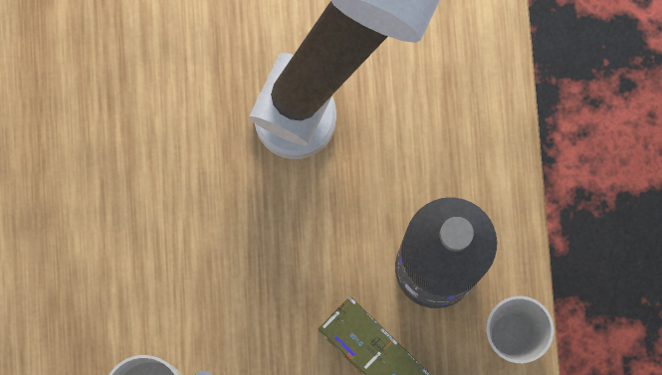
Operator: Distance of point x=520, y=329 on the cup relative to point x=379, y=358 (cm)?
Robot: 16
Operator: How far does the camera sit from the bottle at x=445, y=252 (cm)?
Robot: 167
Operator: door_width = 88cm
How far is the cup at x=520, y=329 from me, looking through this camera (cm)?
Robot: 194
